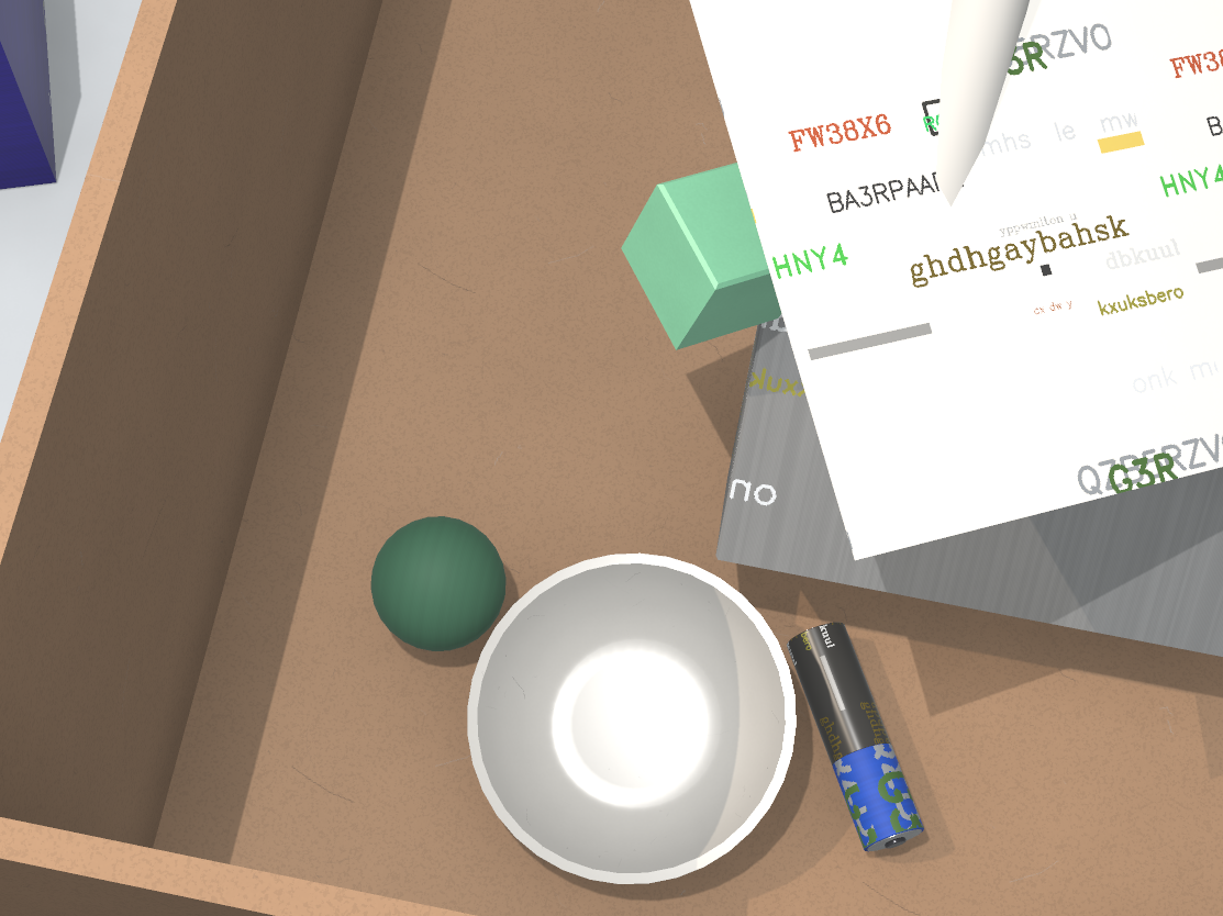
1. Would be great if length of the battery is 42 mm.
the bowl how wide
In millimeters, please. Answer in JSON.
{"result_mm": 94}
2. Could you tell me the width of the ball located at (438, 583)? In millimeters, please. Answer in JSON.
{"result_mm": 39}
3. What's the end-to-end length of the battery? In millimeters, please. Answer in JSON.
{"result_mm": 67}
